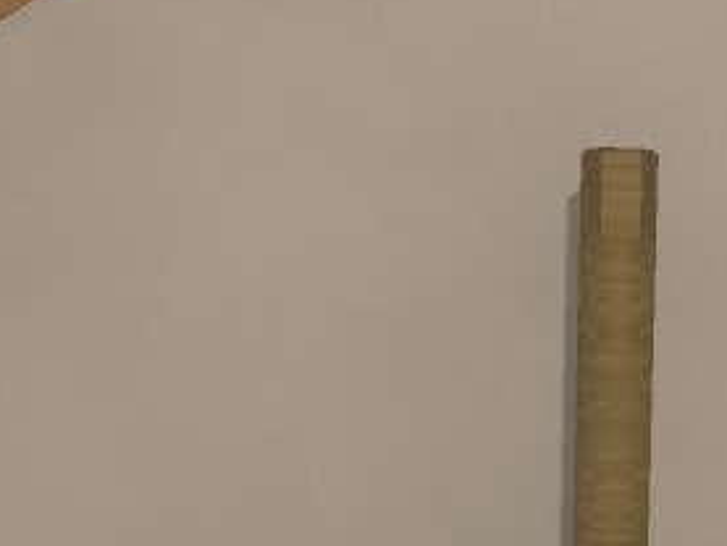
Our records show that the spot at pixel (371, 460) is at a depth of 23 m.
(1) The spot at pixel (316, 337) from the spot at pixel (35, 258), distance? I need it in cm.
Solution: My estimate is 3 centimeters.
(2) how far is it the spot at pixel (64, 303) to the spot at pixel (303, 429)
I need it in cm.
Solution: Around 3 centimeters, point to point.
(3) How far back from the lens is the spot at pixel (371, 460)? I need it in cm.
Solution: I think there's been a mix-up: it looks like 23 centimeters, not 23 m.
